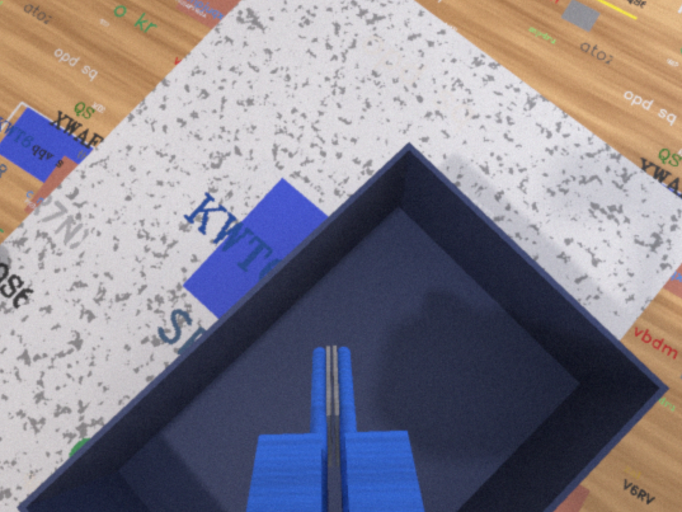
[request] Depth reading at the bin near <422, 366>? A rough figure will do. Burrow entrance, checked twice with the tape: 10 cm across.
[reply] 30 cm
